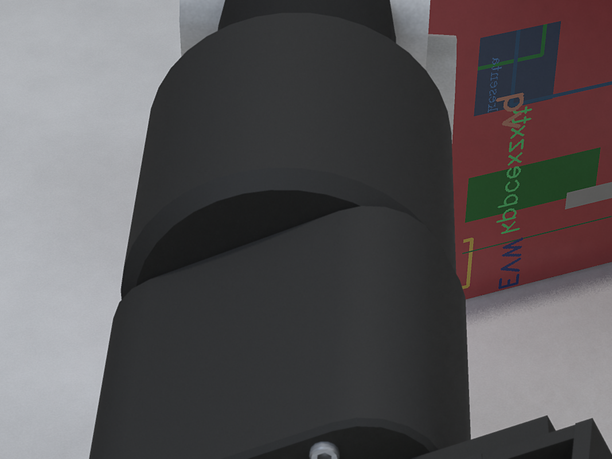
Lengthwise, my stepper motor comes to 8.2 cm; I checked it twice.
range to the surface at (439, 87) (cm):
59
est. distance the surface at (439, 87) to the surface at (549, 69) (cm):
23
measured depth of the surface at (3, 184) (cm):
92
